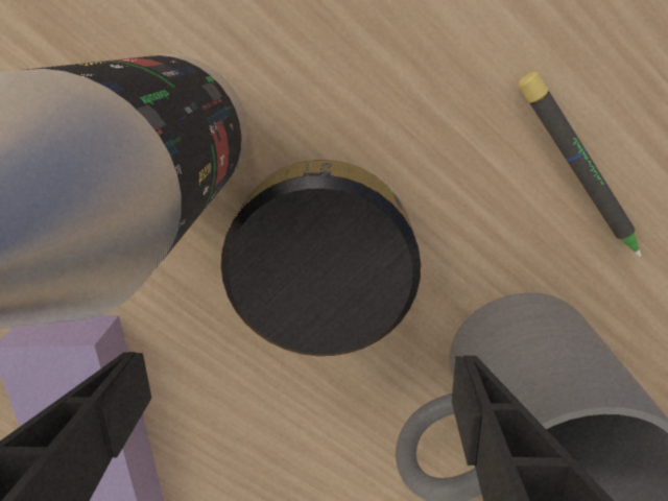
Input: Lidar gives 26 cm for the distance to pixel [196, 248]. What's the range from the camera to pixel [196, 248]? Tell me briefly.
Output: You said it's 26 cm.
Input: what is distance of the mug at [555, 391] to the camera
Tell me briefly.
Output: 20 cm.
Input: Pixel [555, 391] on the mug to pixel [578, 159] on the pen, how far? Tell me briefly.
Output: 10 cm
